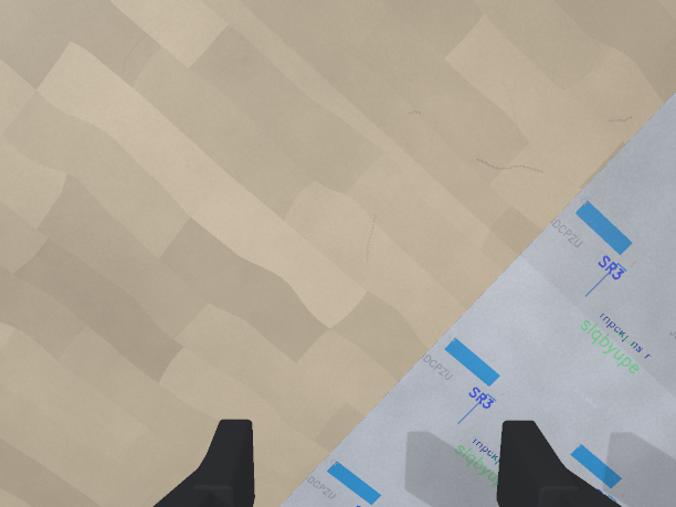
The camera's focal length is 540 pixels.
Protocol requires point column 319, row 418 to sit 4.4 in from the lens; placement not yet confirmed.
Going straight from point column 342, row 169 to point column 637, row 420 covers 5.4 in.
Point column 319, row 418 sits 7.5 in from the camera.
